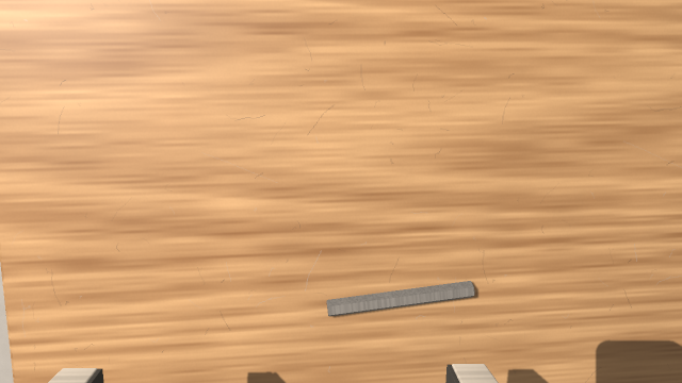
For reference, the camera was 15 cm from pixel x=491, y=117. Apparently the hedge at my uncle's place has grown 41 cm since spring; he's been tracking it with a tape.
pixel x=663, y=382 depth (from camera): 16.6 cm
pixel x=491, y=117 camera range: 15 cm
